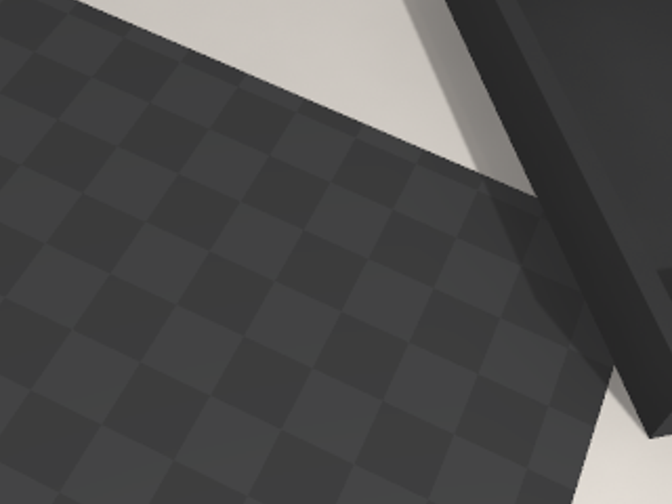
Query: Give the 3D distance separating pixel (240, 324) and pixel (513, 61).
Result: 11.4 centimeters
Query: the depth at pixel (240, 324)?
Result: 29.7 centimeters
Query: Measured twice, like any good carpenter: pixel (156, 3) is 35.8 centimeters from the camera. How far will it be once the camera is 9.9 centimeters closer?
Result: 25.9 centimeters
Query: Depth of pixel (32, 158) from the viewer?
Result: 31.5 centimeters
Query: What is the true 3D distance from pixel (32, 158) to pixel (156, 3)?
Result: 7.2 centimeters
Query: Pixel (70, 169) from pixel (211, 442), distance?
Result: 8.8 centimeters
